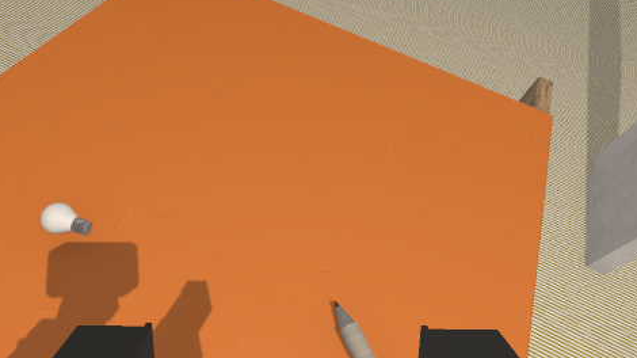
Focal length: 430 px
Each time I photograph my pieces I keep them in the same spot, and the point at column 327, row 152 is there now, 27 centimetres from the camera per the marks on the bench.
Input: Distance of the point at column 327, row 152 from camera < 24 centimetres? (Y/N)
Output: N.
